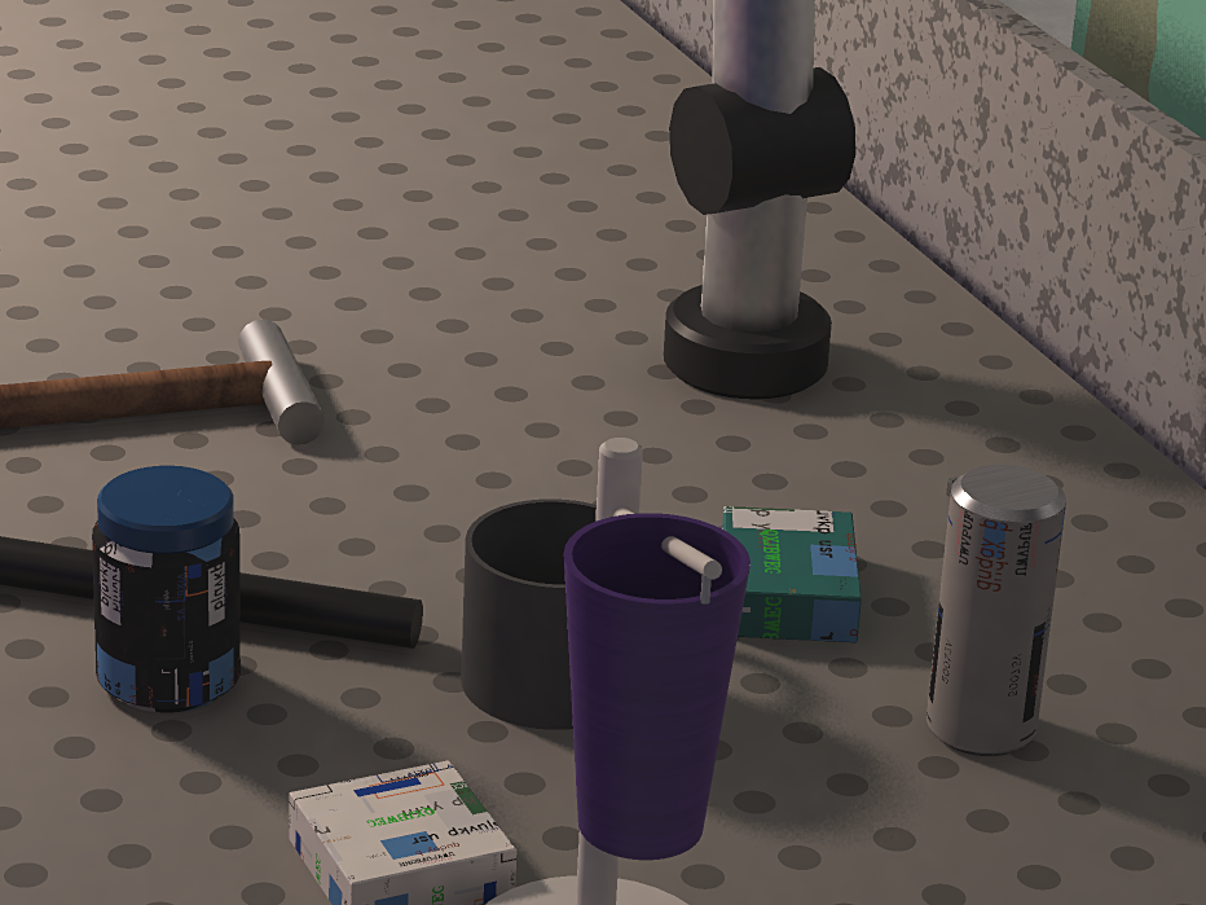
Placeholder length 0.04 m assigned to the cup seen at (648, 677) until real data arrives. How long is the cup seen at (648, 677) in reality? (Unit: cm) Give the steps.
Depth ~ 124.4 cm
Endpoints: (657, 513), (657, 859)
Apparent size = 859 - 513 = 346 px
Focal length ~ 3380 px
Actual size = depth * apparent size / focal length = 124.4 * 346 / 3380 = 12.7 cm
